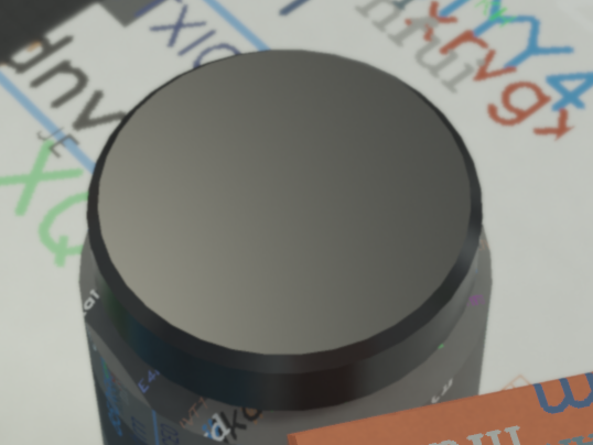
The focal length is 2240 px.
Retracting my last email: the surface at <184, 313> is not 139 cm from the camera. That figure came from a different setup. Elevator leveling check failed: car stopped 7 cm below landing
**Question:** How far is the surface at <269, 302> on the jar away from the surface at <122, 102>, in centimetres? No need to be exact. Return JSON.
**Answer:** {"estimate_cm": 21}

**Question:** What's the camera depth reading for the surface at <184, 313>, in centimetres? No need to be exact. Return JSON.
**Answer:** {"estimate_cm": 33}

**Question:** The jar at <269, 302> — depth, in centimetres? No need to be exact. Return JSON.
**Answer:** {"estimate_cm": 33}

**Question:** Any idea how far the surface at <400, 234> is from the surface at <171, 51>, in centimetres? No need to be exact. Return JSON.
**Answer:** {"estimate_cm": 22}

